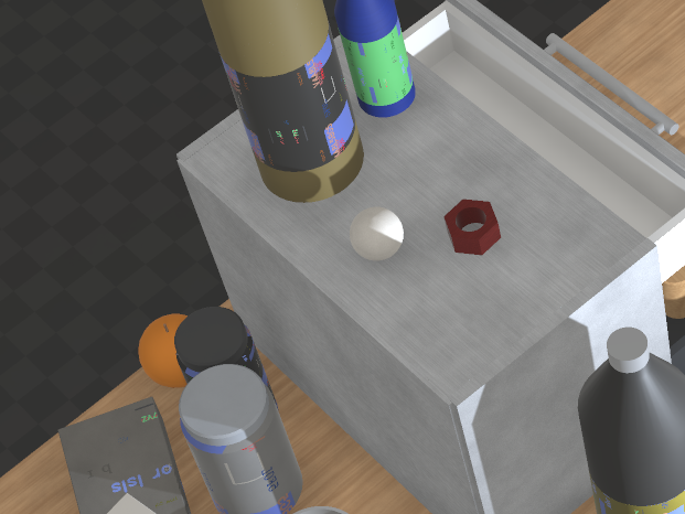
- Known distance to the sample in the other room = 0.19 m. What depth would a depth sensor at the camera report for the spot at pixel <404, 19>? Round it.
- About 3.5 m
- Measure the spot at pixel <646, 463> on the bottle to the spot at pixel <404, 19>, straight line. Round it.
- About 1.9 m
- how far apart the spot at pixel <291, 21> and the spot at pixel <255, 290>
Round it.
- About 0.3 m
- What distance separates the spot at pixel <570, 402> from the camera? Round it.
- About 1.8 m
